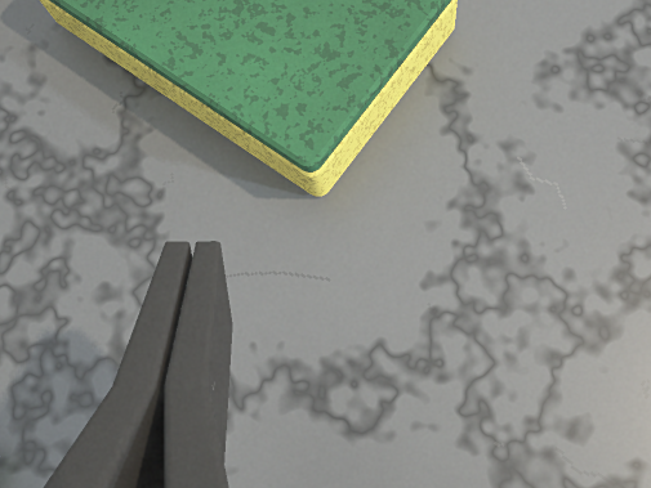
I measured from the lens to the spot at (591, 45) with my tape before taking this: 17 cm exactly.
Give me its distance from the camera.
17 cm

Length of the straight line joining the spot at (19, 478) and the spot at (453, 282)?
~9.8 cm

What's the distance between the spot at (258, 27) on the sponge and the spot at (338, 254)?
~5.1 cm

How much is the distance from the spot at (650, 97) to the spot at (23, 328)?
~14.7 cm

